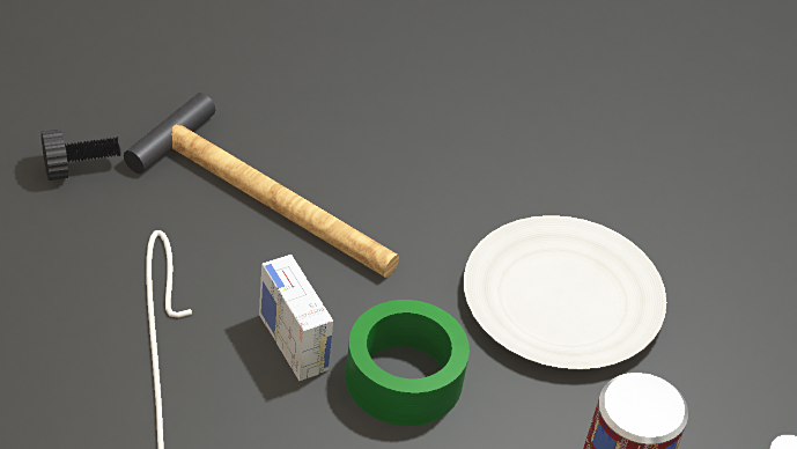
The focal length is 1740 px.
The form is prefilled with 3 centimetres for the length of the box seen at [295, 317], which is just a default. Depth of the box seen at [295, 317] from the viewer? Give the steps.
True span ≈ 11.1 cm
Edge pixels: (264, 264), (327, 370)
Span in the image = √((327 - 264)² + (370 - 264)²) = 123 px
Distance = focal length × true span / span in the image = 1740 × 11.1 / 123 = 157.0 cm
